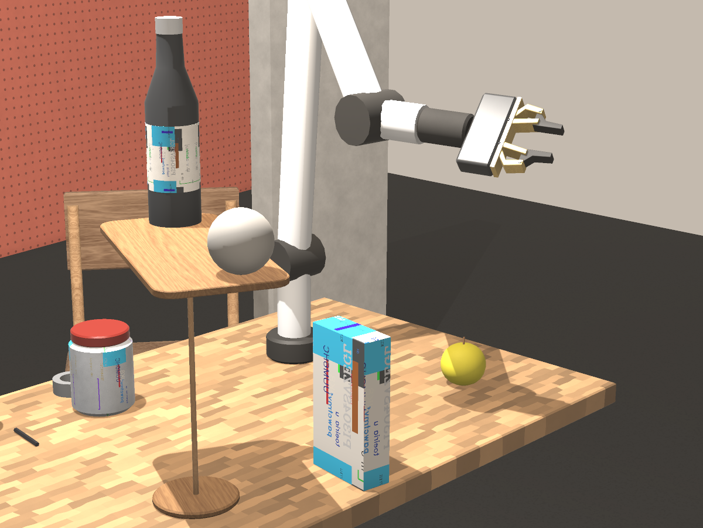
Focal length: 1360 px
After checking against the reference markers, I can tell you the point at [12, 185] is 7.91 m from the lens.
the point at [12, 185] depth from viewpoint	7.91 m
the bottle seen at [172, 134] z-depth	2.04 m
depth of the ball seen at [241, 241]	1.79 m
